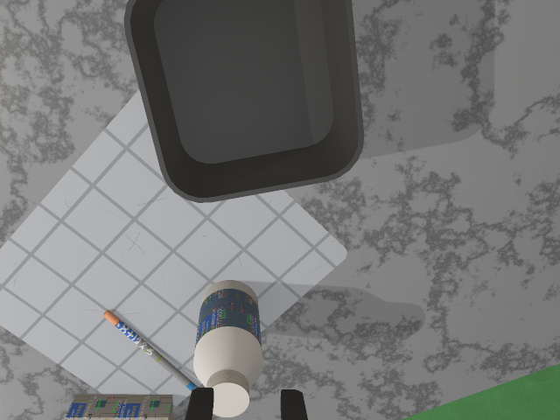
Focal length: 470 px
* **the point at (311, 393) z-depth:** 472 mm
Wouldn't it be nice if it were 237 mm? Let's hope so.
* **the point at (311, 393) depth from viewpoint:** 472 mm
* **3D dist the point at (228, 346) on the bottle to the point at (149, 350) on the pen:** 129 mm
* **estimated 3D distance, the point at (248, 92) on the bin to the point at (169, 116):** 64 mm
